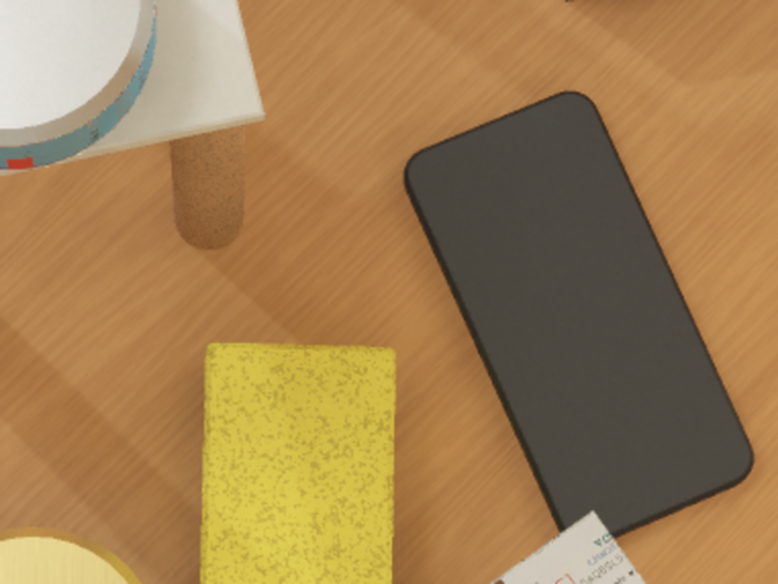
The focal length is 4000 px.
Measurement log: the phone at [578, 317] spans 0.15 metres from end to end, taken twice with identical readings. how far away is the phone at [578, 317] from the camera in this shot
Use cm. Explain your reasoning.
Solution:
True span = 15.0 cm (given)
Edges: (489, 121), (667, 515)
Span in pixels = √((667 - 489)² + (515 - 121)²) = 432 px
Depth = focal length · true span / span in pixels = 4000 · 15.0 / 432 = 138.9 cm
